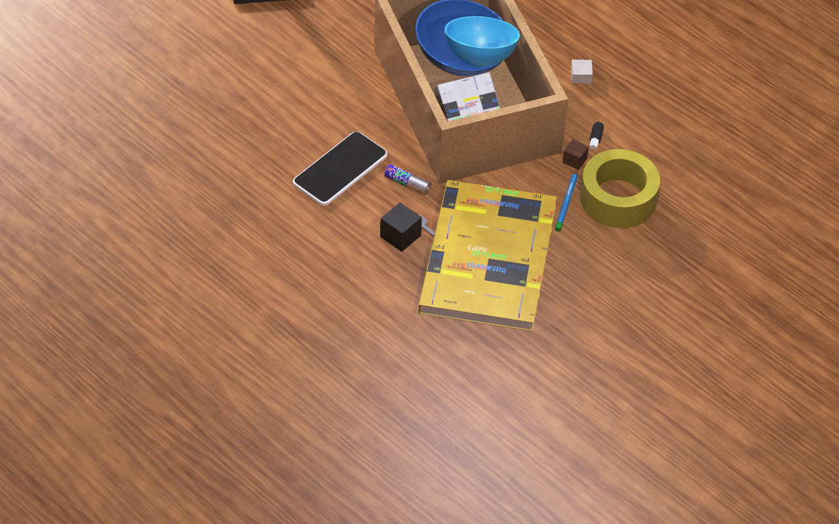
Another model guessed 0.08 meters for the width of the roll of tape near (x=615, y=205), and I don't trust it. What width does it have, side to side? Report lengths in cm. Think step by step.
Depth ≈ 328.3 cm
Edge pixels: (581, 183), (657, 193)
Apparent span = √((657 - 581)² + (193 - 183)²) = 77 px
Focal length ≈ 2220 px
True span = depth × apparent span / focal length = 328.3 × 77 / 2220 = 11.4 cm
